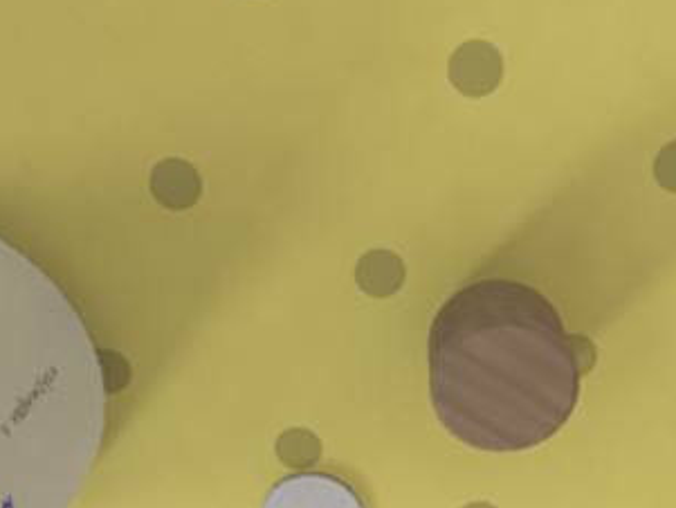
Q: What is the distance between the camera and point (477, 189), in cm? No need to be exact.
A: 20 cm.
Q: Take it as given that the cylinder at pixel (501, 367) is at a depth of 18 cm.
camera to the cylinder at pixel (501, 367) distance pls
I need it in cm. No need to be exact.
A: 18 cm.
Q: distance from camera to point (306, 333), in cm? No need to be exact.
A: 20 cm.
